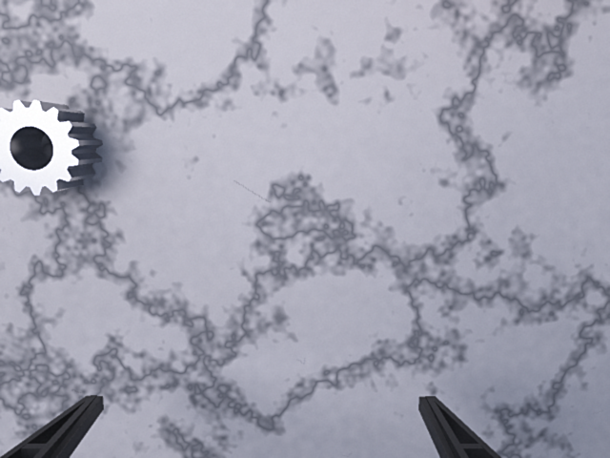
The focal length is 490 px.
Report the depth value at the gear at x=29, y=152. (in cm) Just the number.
17.3
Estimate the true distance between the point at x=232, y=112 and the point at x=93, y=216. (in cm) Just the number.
6.6
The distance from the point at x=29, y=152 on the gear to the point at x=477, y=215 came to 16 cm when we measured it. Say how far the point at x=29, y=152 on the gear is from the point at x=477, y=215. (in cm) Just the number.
16
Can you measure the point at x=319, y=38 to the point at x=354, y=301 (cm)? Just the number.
9.6
